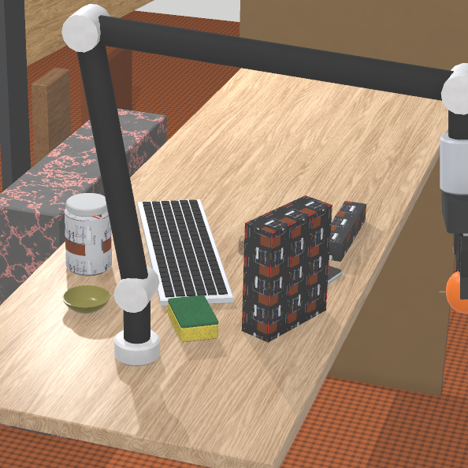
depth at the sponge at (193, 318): 237 cm
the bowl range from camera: 249 cm
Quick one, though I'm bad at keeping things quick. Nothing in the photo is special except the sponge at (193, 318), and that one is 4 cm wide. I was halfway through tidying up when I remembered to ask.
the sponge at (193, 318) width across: 4 cm
